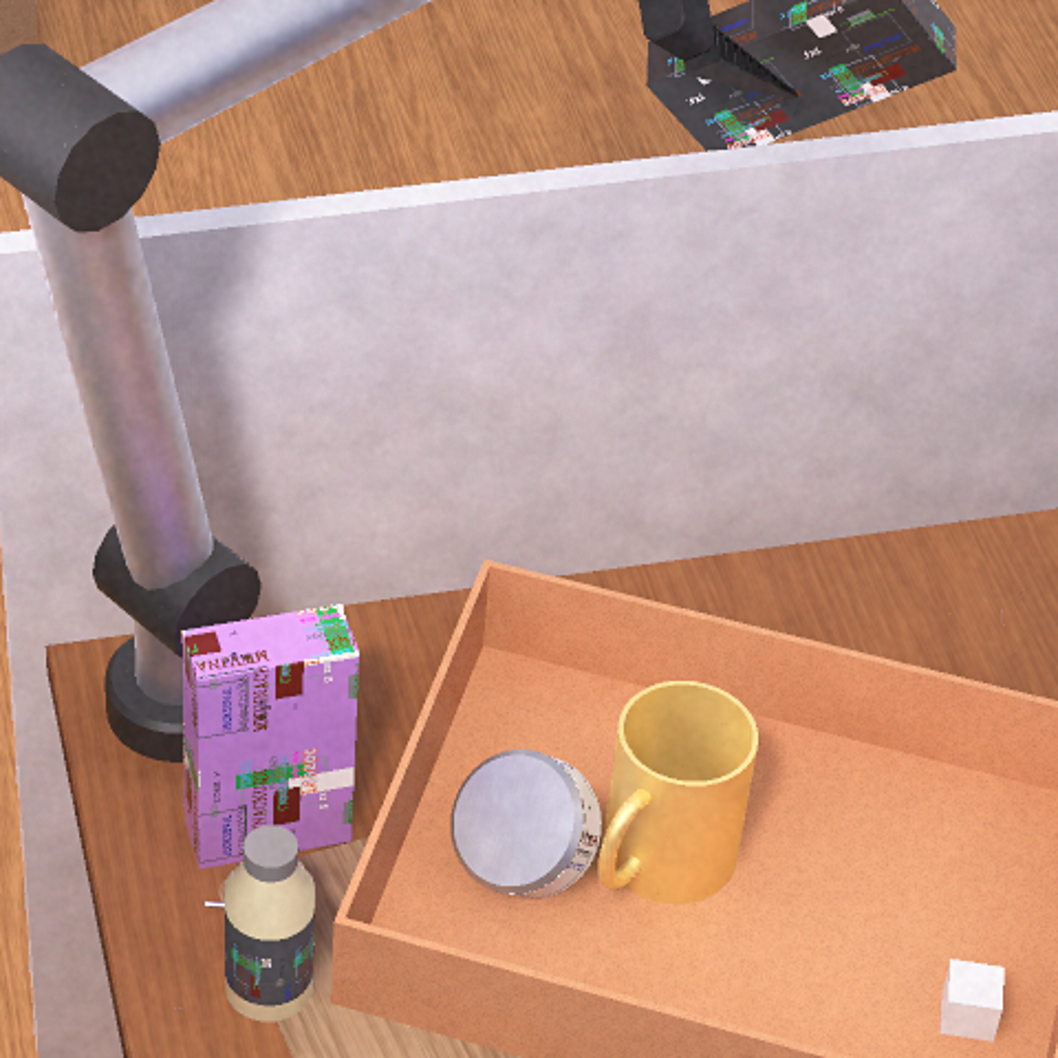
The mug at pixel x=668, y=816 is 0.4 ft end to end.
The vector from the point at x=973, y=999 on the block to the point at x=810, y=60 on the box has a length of 1.9 ft.
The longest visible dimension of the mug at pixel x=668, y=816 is 0.4 ft.
